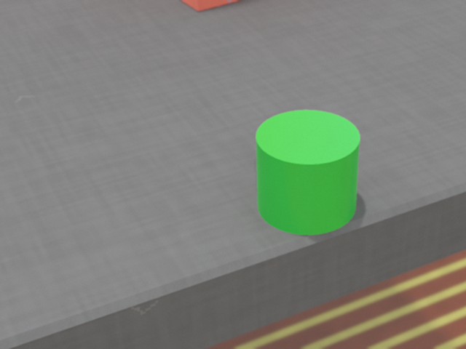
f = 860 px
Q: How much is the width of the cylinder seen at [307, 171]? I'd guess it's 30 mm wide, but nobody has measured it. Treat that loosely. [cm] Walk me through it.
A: Distance from the camera ≈ 25.5 cm
Edges: (257, 172), (357, 172)
Size in the image = 357 − 257 = 100 px
True size = distance from the camera × size in the image ÷ focal length = 25.5 × 100 ÷ 860 = 3.0 cm
